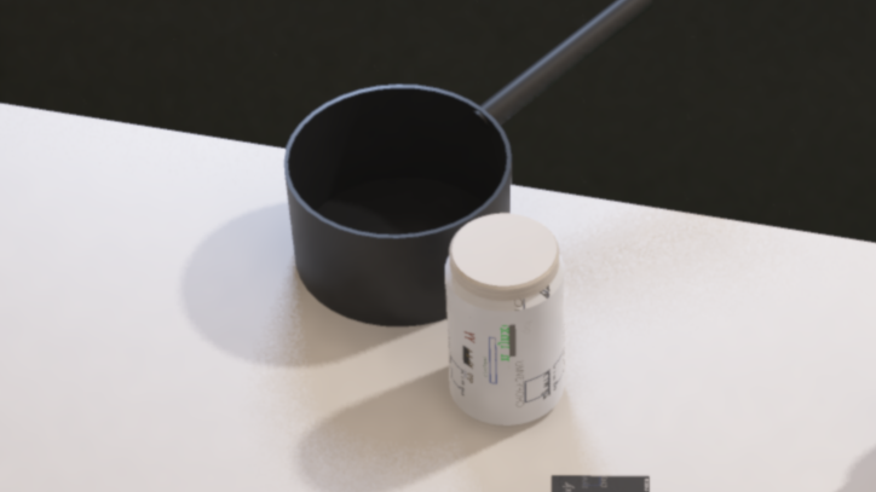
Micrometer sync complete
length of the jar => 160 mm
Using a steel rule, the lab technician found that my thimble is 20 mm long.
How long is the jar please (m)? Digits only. 0.16
